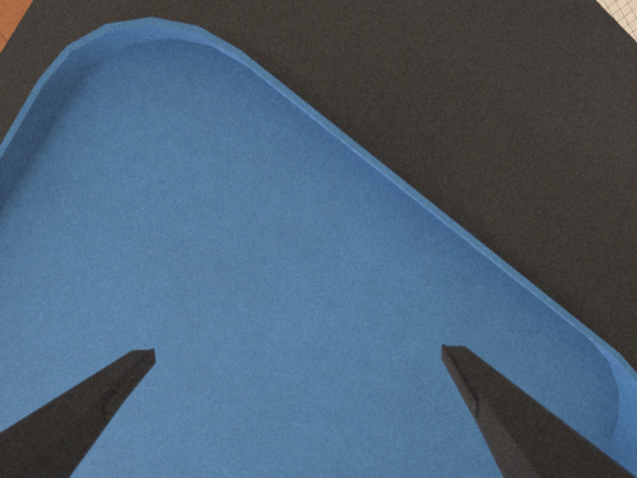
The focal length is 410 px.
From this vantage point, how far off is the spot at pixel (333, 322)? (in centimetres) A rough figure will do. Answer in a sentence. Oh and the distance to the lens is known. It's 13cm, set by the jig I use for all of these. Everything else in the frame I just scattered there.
Relative to the camera, the spot at pixel (333, 322) sits at a depth of 13cm.
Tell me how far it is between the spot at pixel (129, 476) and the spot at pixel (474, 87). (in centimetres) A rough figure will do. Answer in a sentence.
In the real scene, the spot at pixel (129, 476) and the spot at pixel (474, 87) are separated by 17cm, point to point.
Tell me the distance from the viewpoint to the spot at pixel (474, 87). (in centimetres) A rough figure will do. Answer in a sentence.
The distance between the lens and the spot at pixel (474, 87) is 12cm.
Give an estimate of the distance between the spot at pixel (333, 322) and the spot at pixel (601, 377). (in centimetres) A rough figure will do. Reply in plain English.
Straight-line distance, the spot at pixel (333, 322) to the spot at pixel (601, 377): 9cm.
